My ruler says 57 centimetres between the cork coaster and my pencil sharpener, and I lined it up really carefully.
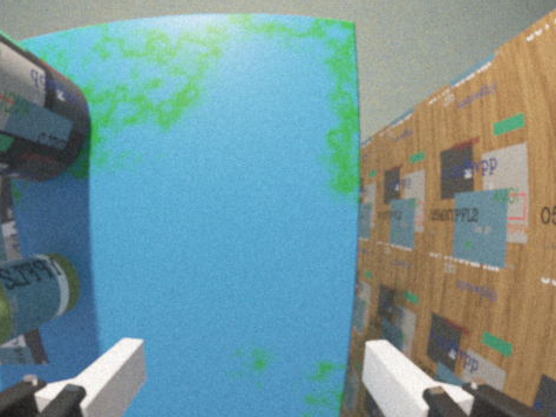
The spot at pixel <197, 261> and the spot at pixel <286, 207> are 6.2 centimetres apart.
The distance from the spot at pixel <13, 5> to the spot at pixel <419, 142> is 164.6 centimetres.
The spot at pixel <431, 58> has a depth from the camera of 104.8 centimetres.
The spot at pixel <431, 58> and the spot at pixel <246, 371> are 121.3 centimetres apart.
